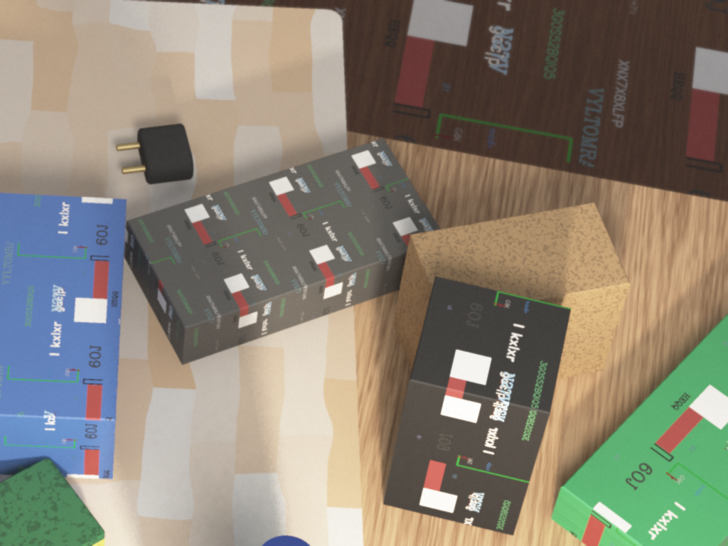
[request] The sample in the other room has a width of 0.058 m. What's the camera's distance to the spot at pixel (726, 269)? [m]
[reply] 1.6 m
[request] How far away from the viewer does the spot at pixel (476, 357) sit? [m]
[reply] 1.4 m
